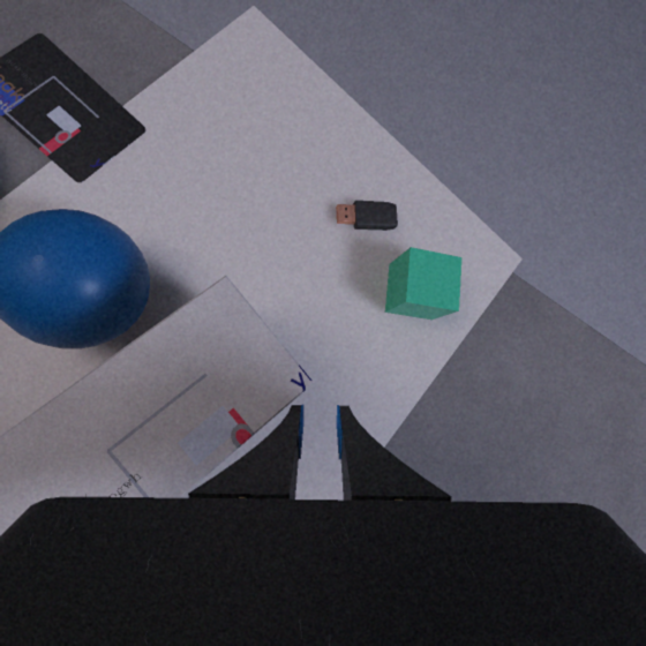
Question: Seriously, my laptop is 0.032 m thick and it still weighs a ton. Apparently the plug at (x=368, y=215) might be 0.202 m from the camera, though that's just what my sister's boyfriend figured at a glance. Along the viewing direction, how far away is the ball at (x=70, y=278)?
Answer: 0.154 m.

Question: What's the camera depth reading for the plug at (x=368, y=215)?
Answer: 0.248 m.

